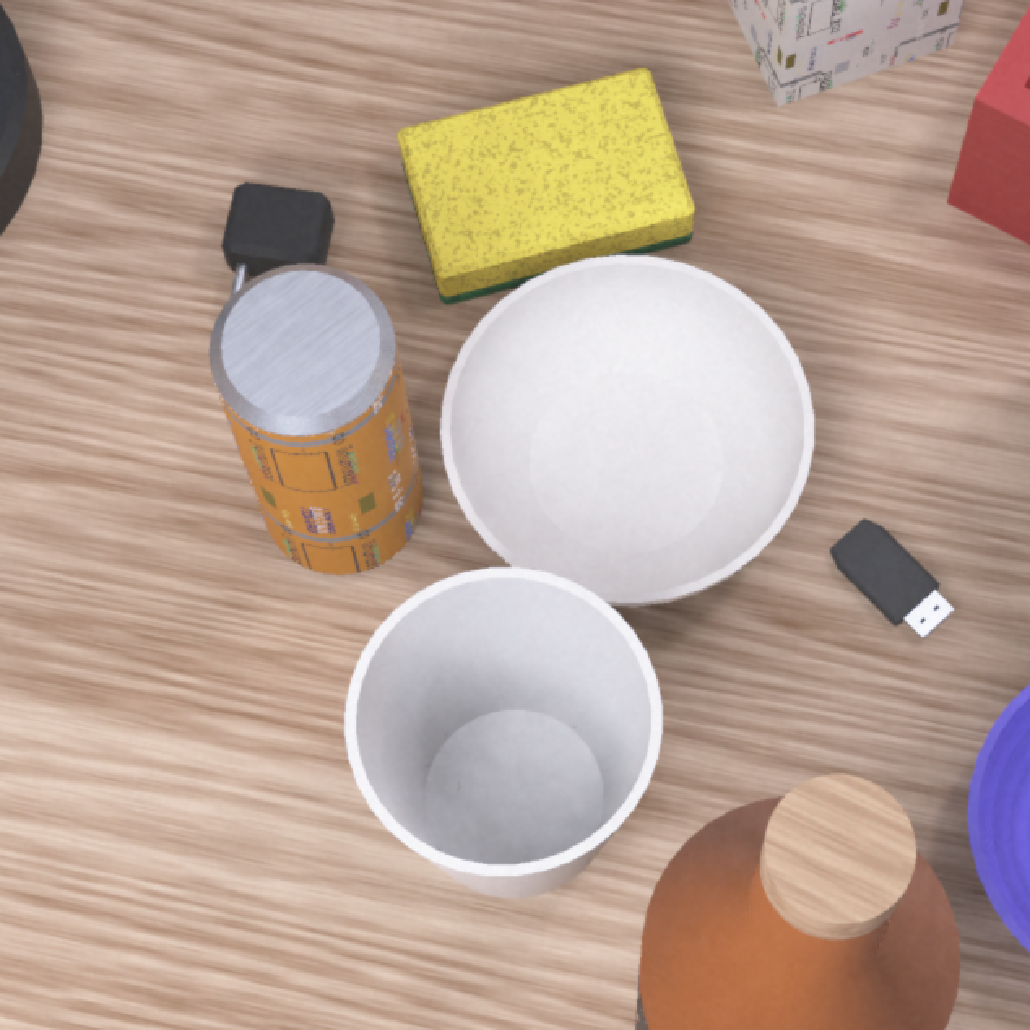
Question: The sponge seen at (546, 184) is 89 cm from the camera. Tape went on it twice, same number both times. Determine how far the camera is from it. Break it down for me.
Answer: Distance ≈ 89.0 cm (from the question)
Answer: 89.0 cm
